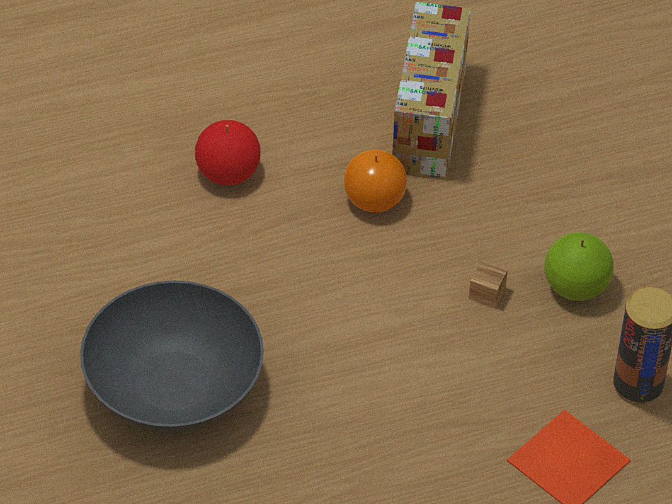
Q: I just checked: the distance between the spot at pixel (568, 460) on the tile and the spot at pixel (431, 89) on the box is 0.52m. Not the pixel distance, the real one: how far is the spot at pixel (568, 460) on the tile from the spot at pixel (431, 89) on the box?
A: 0.52m
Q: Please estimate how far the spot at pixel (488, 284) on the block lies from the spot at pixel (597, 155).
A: 0.29m
